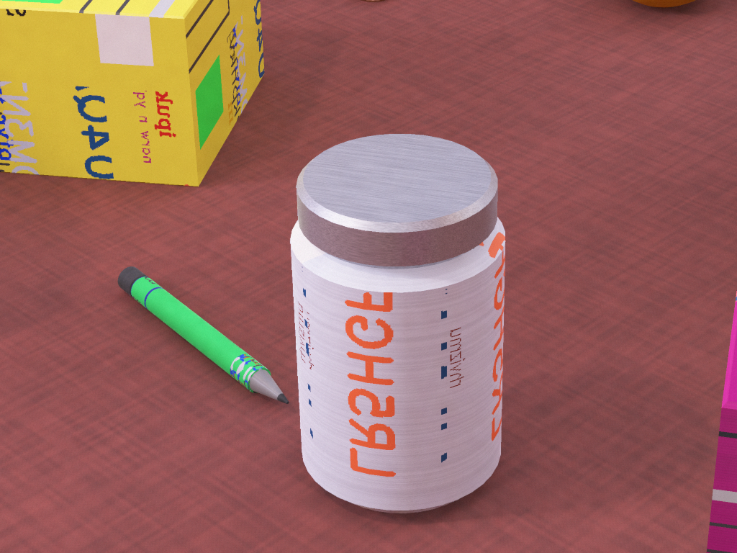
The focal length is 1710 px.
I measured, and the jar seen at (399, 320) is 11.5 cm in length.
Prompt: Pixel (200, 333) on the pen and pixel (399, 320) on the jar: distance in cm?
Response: 13.6 cm

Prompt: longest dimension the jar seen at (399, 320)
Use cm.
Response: 11.5 cm

